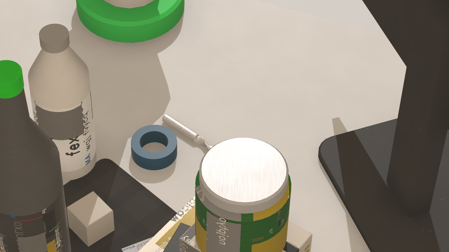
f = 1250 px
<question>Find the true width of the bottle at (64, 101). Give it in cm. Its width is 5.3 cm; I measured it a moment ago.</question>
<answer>5.3 cm wide.</answer>
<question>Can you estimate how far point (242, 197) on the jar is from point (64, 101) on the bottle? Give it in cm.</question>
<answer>I get 25.8 cm.</answer>
